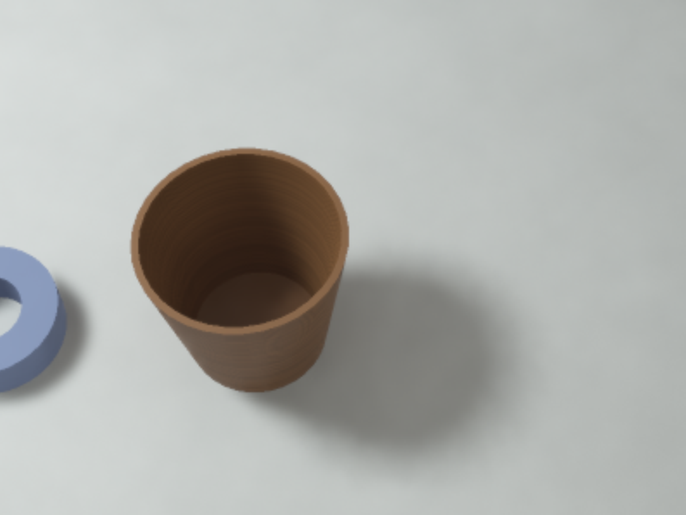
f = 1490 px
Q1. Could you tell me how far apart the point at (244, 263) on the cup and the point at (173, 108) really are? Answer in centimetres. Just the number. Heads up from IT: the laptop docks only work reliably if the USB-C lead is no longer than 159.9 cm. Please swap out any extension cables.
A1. 10.2

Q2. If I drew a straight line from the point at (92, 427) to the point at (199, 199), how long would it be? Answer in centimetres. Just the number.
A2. 10.8

